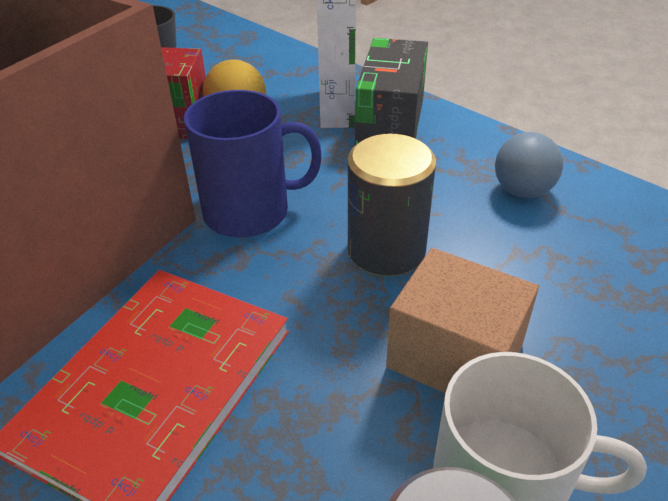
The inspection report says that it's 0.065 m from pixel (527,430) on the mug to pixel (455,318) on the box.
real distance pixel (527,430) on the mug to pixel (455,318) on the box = 0.065 m
